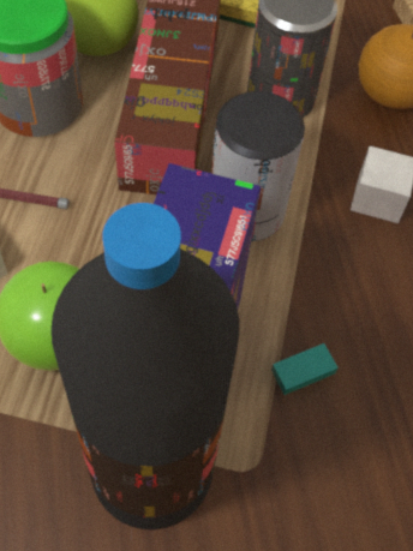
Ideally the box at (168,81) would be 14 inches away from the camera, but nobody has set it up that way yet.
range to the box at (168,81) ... 25.8 inches
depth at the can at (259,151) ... 22 inches
